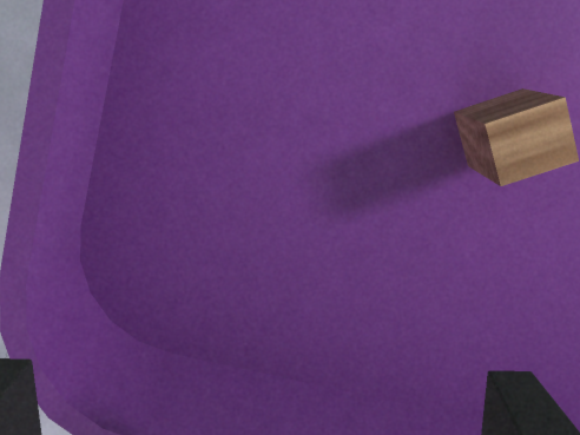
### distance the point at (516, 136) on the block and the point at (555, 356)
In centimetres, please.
It comes to 9.5 cm.

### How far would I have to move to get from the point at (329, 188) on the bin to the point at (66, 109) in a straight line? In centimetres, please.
8.8 cm

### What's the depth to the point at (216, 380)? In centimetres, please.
Roughly 21.2 cm from the viewpoint.

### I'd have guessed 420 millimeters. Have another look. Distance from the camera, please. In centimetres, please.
About 21.2 cm from the camera.

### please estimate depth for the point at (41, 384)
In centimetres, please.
Close to 16.5 cm.

